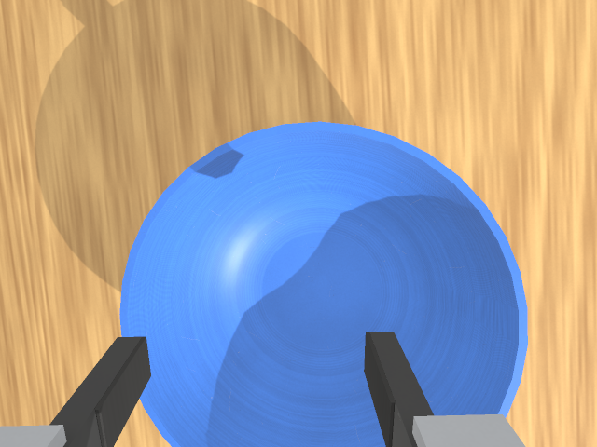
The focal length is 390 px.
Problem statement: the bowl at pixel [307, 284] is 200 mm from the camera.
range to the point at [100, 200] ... 213 mm
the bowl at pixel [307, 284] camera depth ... 200 mm
